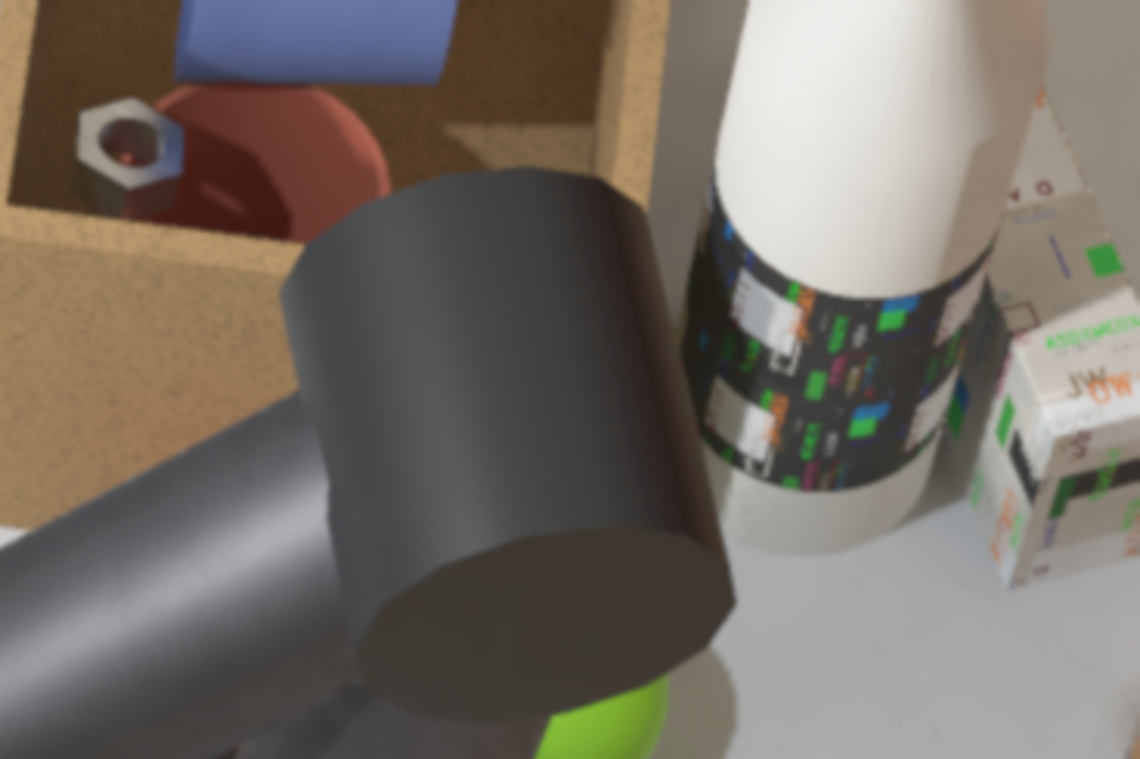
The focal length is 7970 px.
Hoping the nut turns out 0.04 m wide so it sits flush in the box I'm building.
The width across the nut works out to 0.03 m.
